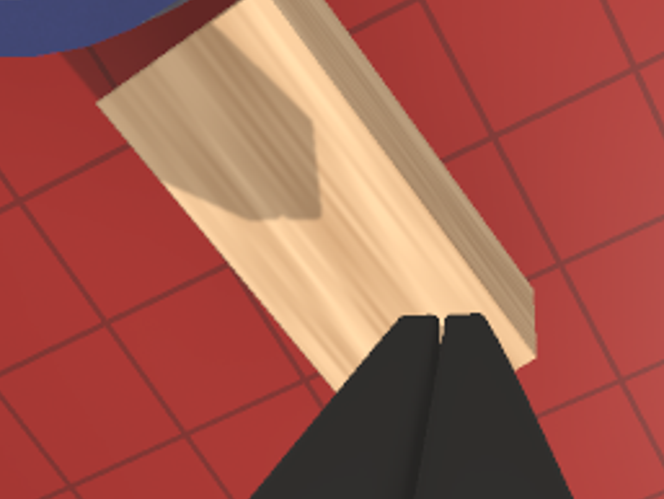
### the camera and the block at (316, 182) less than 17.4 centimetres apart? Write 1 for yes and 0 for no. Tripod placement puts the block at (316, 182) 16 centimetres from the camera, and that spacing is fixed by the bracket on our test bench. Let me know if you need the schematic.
1

